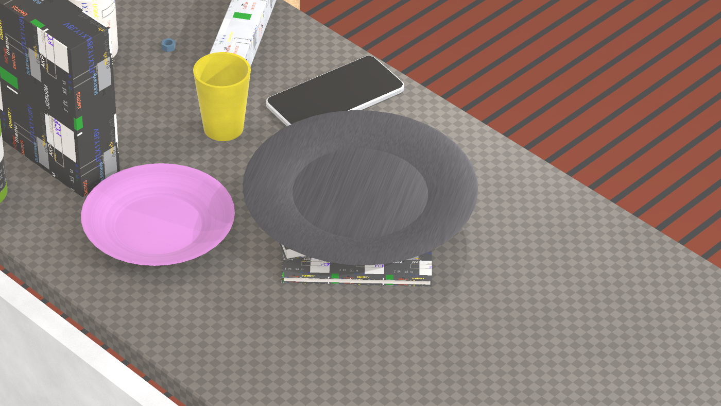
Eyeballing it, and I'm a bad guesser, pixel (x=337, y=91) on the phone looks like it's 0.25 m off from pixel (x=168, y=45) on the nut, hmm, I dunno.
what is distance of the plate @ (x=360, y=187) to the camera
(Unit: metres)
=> approximately 2.79 m
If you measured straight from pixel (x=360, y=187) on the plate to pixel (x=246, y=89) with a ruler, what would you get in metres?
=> approximately 0.19 m
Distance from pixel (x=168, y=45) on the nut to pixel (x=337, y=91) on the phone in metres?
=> approximately 0.23 m
